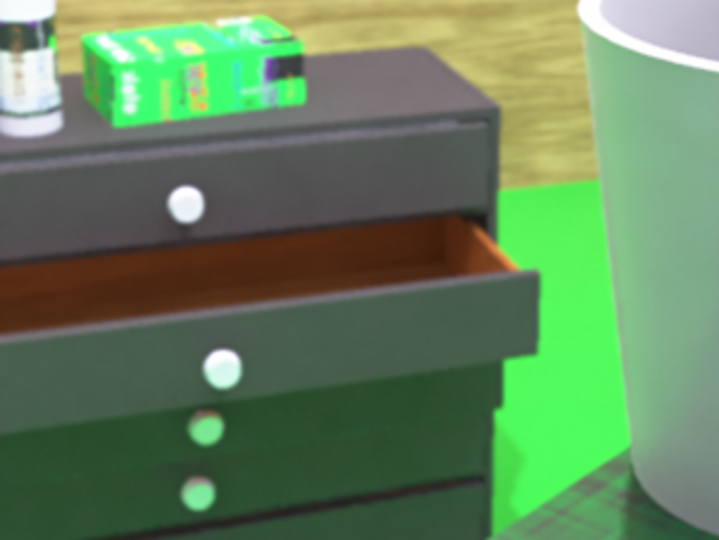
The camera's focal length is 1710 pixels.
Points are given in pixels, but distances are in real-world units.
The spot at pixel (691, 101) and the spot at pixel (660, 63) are 8 mm apart.
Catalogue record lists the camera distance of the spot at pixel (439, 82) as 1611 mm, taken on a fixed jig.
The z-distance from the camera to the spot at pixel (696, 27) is 320 mm.
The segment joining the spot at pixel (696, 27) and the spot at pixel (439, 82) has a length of 1298 mm.
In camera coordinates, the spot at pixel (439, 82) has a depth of 1611 mm.
